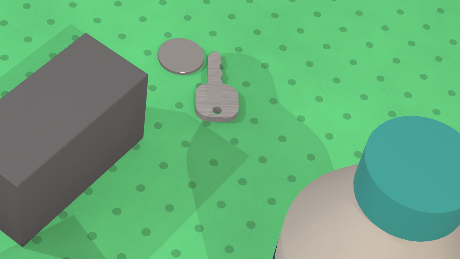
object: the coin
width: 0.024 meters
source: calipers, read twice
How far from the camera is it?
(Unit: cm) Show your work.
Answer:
Physical size ≈ 2.4 cm, as given
Edge pixels: (158, 56), (204, 56)
Size in the image = 204 - 158 = 46 px
Focal length ≈ 980 px
Depth = focal length × physical size / size in the image = 980 × 2.4 / 46 = 51.1 cm
